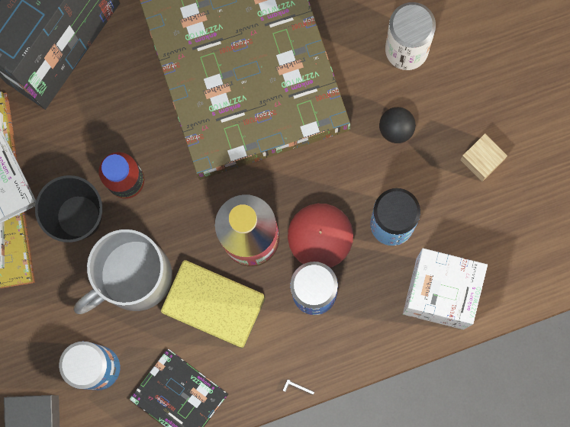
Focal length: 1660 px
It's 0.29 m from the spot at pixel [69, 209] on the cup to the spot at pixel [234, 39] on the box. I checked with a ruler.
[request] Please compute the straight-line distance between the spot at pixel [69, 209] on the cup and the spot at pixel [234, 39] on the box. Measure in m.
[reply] 0.29 m
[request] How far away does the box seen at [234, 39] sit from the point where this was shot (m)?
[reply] 2.01 m
